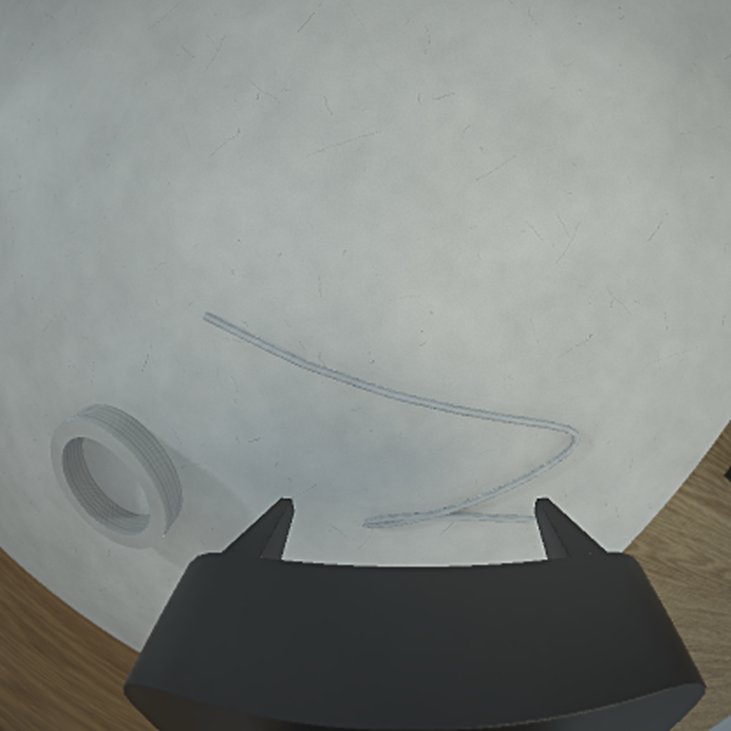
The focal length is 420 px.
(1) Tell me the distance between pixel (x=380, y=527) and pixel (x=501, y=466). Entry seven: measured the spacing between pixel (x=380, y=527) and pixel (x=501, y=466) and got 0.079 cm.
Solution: About 0.079 m, going by the photo. Is 0.079 cm a typo?
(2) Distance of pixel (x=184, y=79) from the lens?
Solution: roughly 0.171 m
